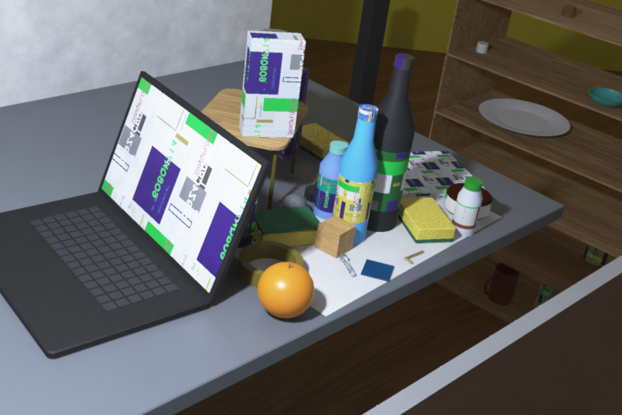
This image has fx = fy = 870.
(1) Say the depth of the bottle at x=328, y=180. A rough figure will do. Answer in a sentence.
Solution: Its depth is about 146 centimetres.
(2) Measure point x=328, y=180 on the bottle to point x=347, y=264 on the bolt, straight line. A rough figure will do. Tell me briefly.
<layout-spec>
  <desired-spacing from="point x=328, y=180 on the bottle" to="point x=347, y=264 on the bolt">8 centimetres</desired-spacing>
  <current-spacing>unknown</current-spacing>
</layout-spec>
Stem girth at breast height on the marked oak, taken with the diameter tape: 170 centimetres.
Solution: roughly 17 centimetres
